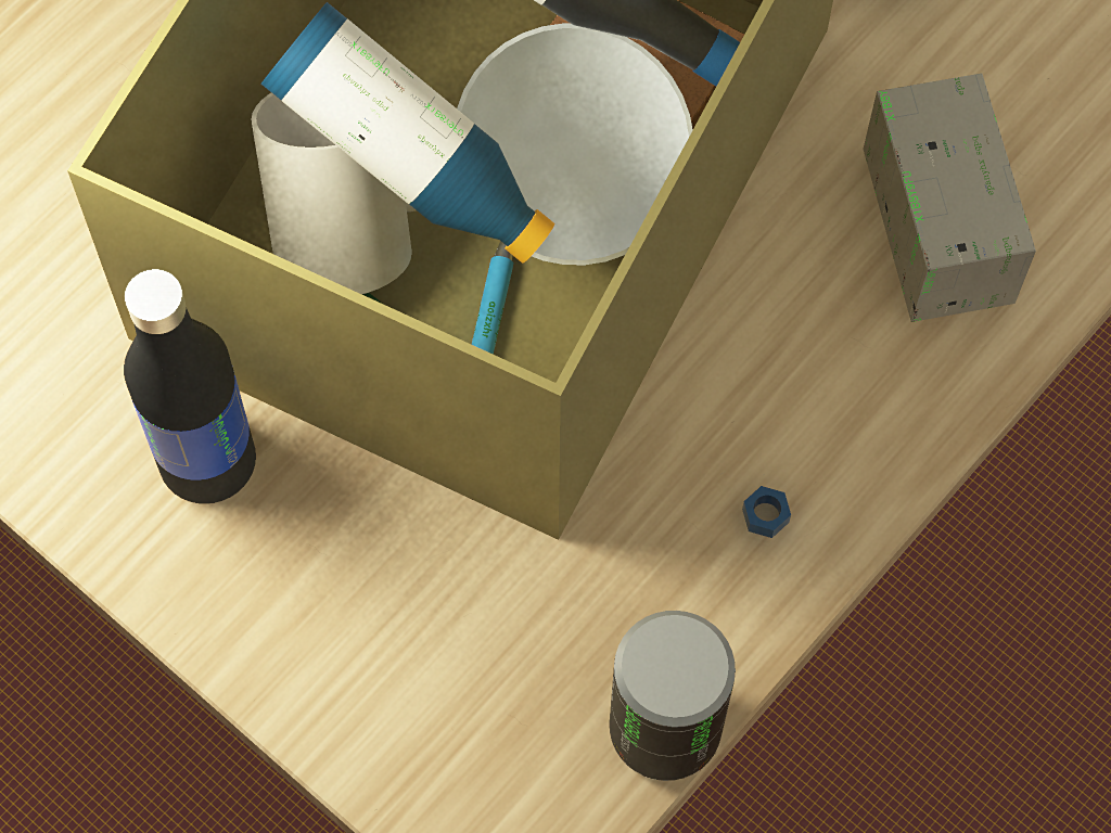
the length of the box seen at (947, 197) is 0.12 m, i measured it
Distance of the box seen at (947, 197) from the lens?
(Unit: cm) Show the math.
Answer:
Actual size: about 12.0 cm (from the question)
Opposite edges: (917, 84), (979, 309)
Size in the image = sqrt((979 - 917)^2 + (309 - 84)^2) = 233 px
Focal length: about 2530 px
Distance from the camera = focal length * actual size / size in the image = 2530 * 12.0 / 233 = 130.3 cm
